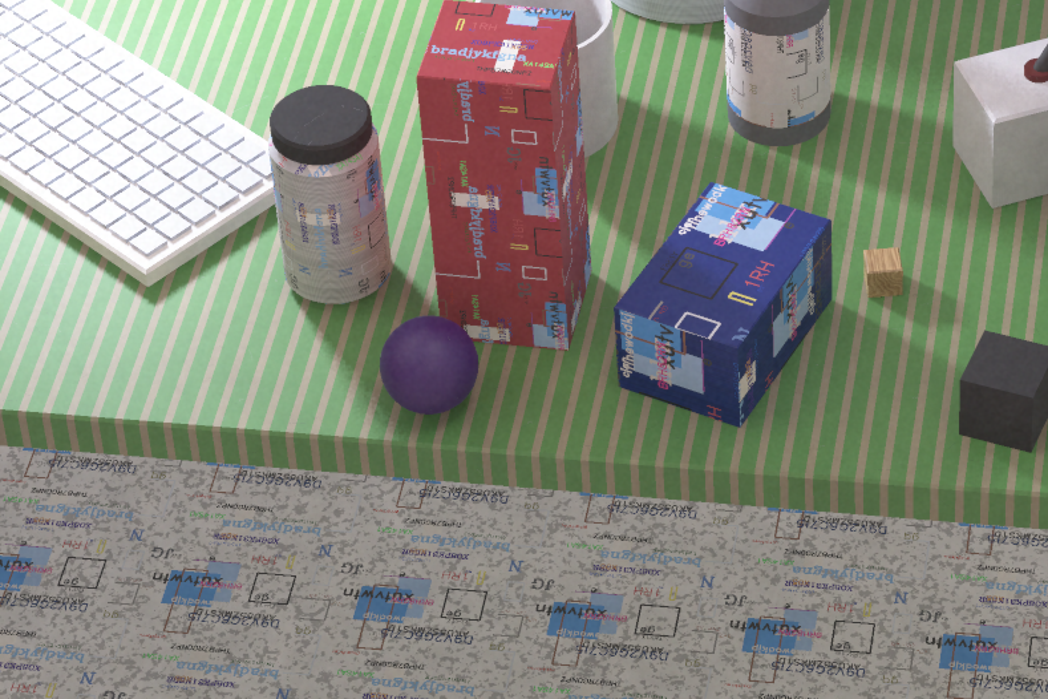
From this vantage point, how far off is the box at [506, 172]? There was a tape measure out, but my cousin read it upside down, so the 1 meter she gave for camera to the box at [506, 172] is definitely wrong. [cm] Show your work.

True size ~ 9.6 cm
Edge pixels: (426, 180), (584, 170)
Size in the image = sqrt((584 - 426)**2 + (180 - 170)**2) = 158 px
Focal length ~ 4100 px
Distance = focal length * true size / size in the image = 4100 * 9.6 / 158 = 249.1 cm
